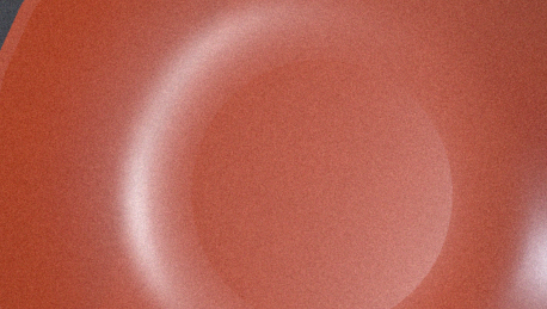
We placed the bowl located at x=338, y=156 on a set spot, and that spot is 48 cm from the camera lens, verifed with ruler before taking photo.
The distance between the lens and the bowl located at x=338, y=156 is 48 cm.
